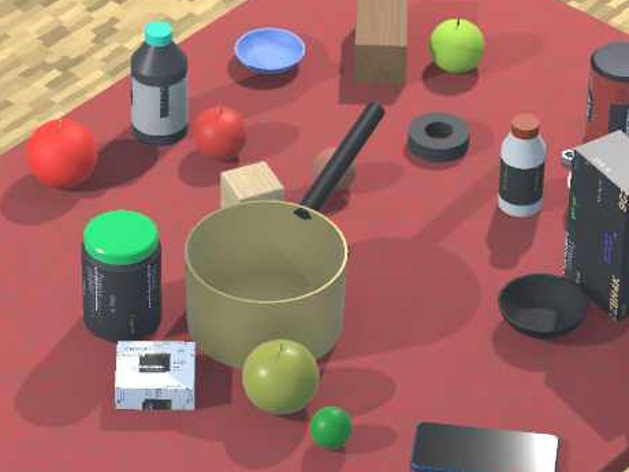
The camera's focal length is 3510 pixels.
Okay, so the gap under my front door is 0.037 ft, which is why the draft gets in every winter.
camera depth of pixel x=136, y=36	17 ft.
